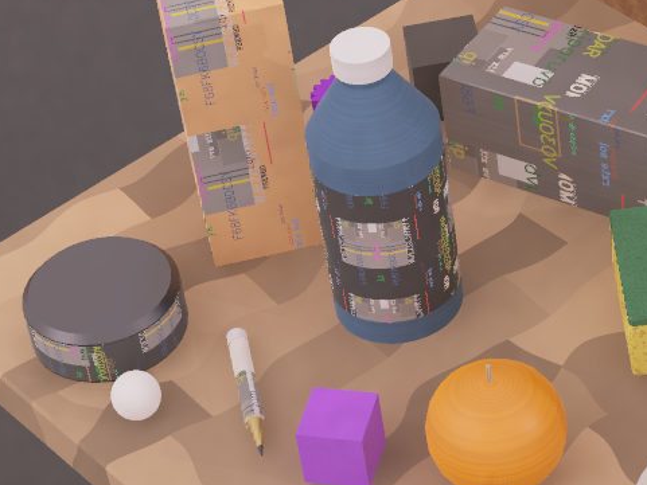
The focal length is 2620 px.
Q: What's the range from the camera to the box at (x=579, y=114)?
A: 1.38 meters
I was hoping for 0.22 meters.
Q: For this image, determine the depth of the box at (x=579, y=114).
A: 1.38 meters
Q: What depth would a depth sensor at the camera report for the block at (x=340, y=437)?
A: 1.27 meters
